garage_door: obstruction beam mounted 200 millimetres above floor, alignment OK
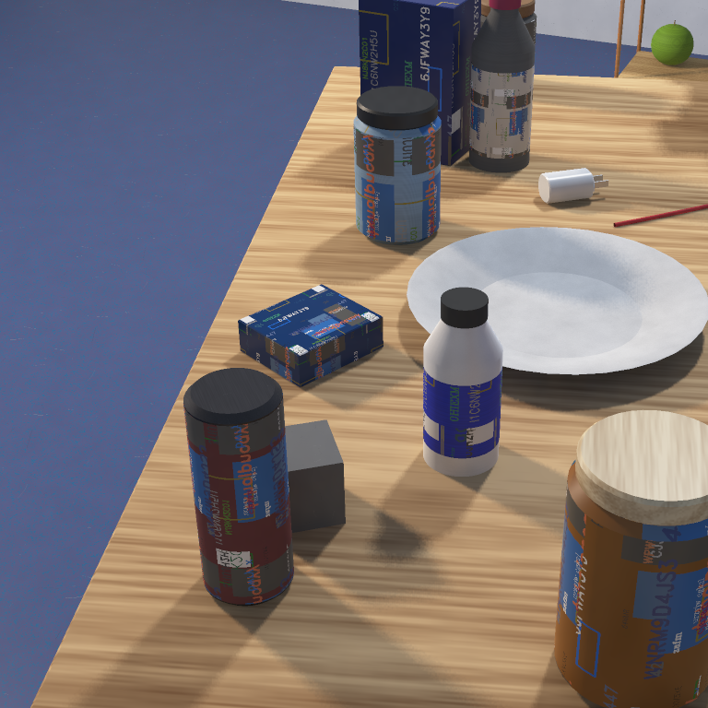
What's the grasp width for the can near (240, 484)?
About 52 millimetres.
